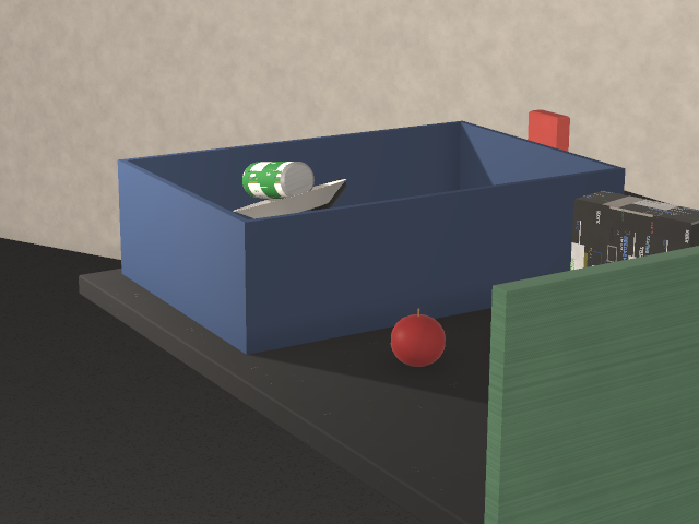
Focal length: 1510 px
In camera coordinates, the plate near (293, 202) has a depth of 2.04 m.
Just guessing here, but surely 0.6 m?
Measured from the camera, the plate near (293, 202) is 2.04 m away.
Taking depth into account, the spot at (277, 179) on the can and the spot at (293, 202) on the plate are 0.07 m apart.
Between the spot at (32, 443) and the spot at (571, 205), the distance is 2.25 m.
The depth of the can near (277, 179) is 2.1 m.
